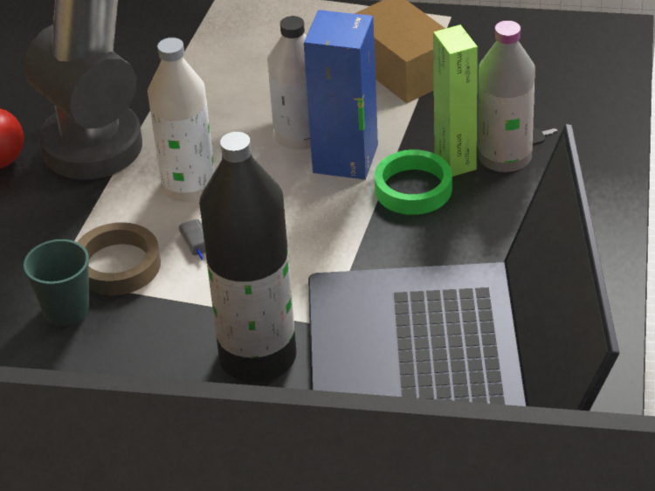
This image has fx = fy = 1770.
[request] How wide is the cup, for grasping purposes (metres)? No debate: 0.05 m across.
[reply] 0.05 m.
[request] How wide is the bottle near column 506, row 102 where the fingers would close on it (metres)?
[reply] 0.05 m.
